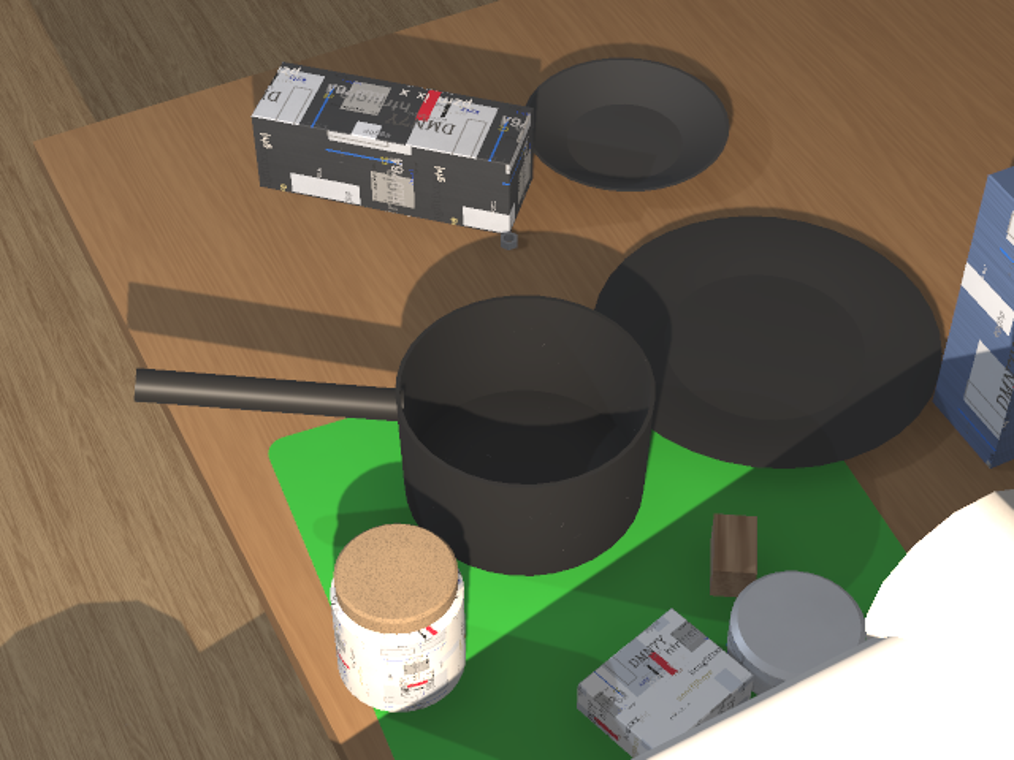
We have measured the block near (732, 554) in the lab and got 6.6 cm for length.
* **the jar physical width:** 9.8 cm
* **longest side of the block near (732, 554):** 6.6 cm
